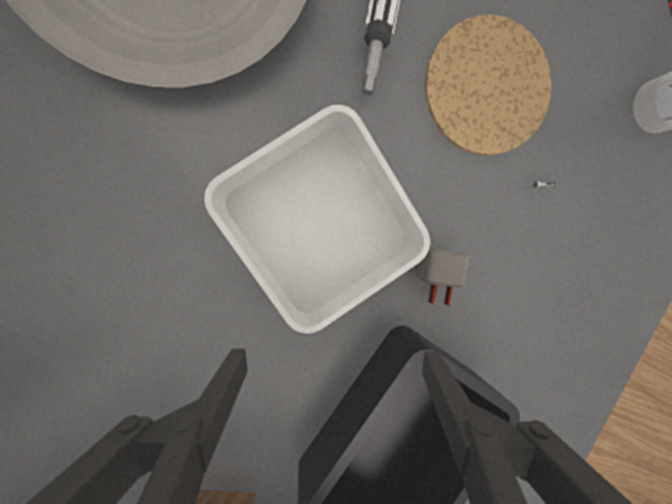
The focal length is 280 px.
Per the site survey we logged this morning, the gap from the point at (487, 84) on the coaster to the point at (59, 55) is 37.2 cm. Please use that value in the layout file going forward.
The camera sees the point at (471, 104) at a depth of 26.9 cm.
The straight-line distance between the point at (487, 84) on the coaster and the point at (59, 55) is 37.2 cm.
